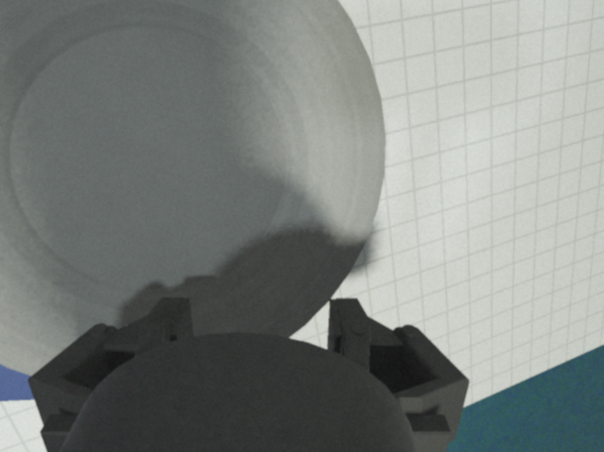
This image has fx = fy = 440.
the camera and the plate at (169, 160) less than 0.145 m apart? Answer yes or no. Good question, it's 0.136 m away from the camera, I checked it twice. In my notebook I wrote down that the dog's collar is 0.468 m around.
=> Yes.
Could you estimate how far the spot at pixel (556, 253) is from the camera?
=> Roughly 0.217 m.
